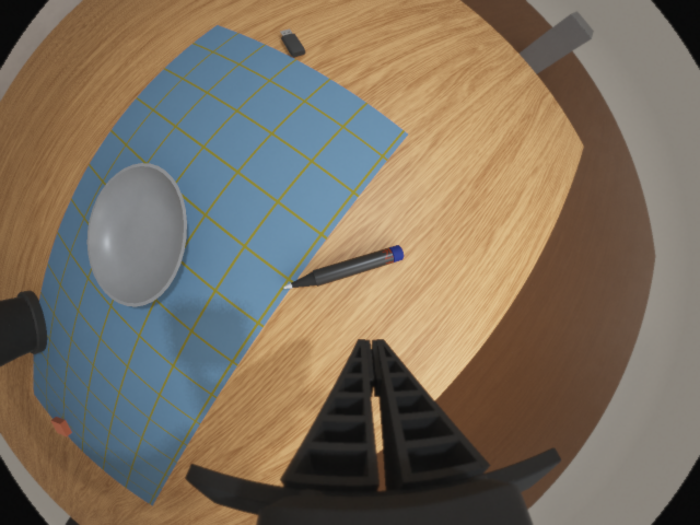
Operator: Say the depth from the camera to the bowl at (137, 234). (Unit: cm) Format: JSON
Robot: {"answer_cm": 17.3}
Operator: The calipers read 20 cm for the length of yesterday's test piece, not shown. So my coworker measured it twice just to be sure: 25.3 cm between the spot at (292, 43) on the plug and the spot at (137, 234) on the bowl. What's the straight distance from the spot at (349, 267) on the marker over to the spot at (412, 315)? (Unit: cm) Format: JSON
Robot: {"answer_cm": 8.2}
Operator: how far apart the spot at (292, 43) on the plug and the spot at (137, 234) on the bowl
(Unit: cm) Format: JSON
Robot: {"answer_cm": 25.3}
